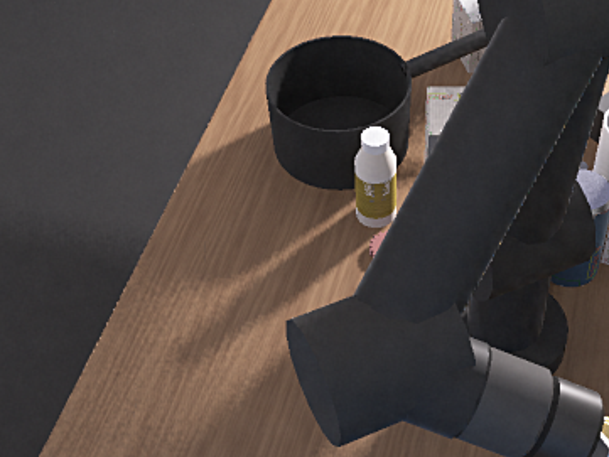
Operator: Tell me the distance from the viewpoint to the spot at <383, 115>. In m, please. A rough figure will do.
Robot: 1.38m
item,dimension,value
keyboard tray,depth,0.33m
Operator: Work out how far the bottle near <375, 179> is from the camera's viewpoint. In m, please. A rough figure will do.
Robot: 1.21m
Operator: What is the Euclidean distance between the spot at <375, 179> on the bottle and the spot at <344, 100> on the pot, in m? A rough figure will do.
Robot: 0.23m
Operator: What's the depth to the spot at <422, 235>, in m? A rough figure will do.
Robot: 0.76m
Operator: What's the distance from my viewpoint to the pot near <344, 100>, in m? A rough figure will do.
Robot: 1.41m
